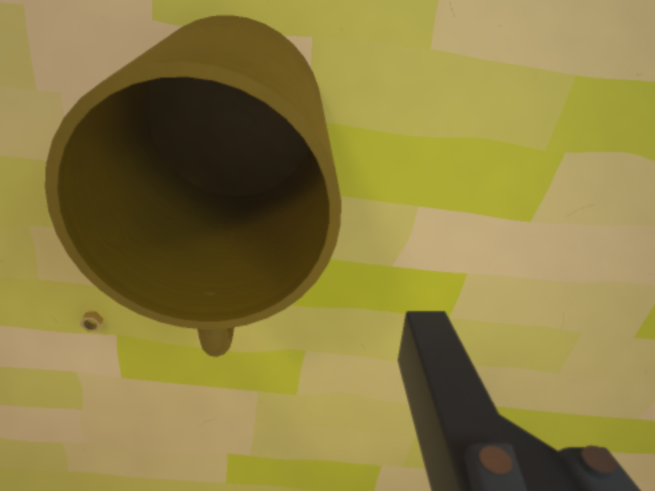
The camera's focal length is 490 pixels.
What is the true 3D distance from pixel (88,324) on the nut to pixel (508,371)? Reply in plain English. About 23.6 cm apart.
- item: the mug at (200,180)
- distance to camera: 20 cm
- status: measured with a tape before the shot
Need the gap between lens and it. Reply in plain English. Depth: 20 cm.
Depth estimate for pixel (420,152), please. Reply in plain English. 20.5 cm.
